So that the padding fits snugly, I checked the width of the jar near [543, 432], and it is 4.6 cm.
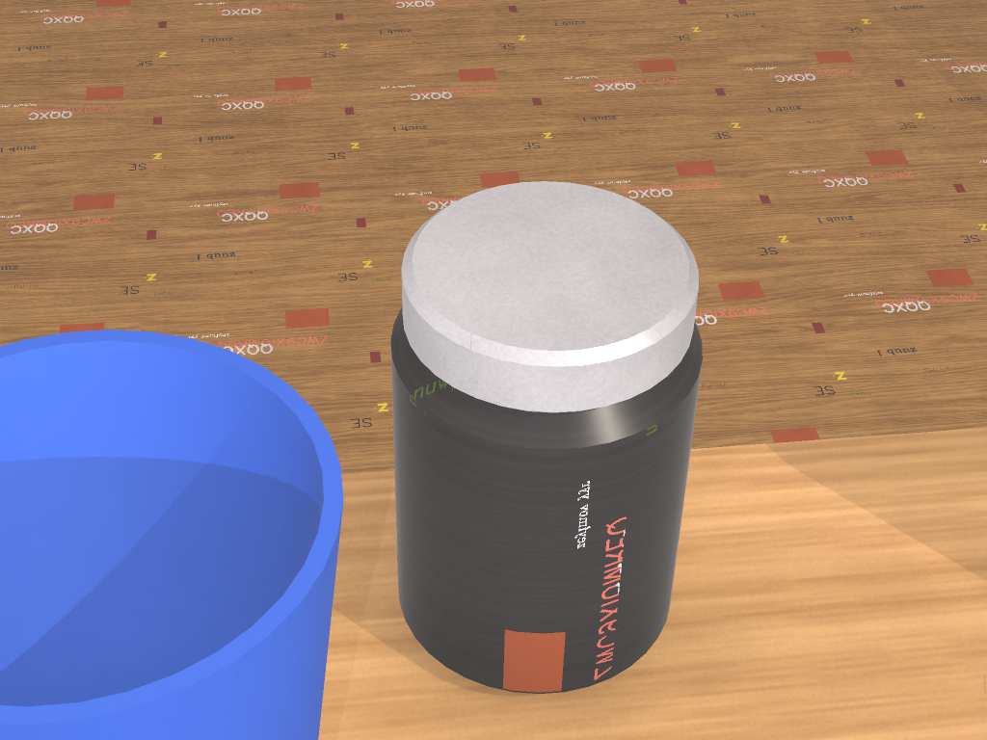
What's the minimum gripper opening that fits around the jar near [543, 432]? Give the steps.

Real span = 4.6 cm (as stated)
So the width is 4.6 cm.
